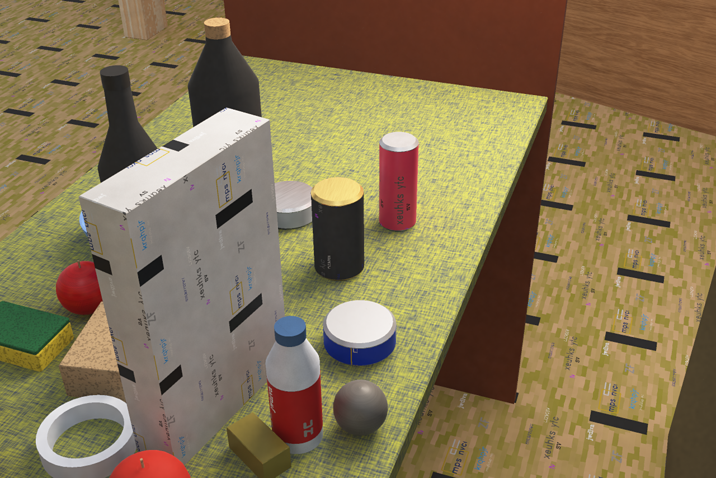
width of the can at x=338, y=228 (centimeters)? 6.4 cm
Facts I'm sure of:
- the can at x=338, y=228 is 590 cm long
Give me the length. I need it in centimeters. It looks closer to 13.3 cm, so I'd double-check that 590 cm.
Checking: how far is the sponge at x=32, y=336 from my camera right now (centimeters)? 96.7 cm
